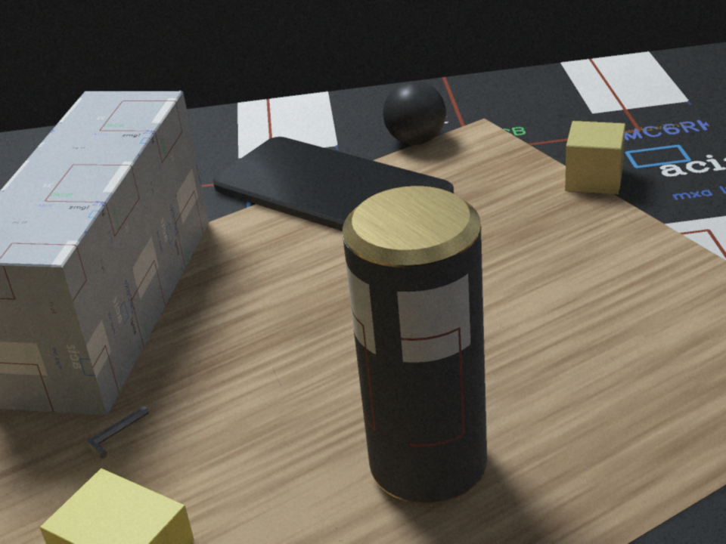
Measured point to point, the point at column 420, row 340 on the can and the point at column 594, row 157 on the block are 0.283 m apart.
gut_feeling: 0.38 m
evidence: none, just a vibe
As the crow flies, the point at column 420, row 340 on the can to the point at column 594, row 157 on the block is 0.283 m.
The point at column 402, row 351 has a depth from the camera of 0.412 m.
